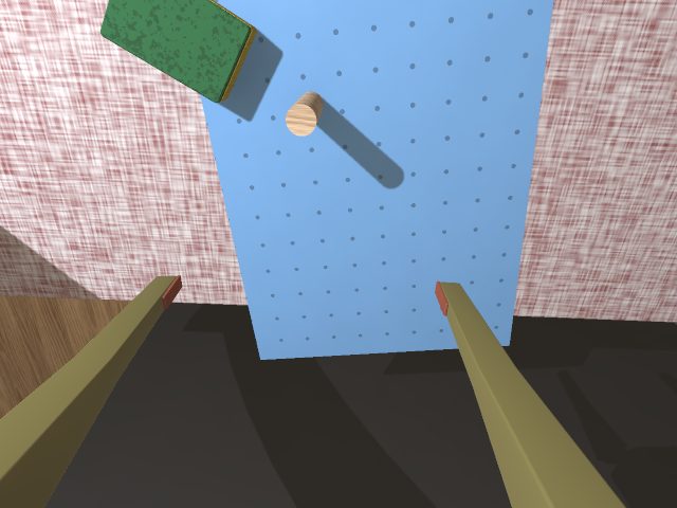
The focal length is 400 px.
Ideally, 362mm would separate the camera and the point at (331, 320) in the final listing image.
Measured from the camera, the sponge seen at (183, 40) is 270mm away.
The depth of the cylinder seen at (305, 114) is 240mm.
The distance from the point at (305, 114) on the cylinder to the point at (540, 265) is 261mm.
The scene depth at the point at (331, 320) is 403mm.
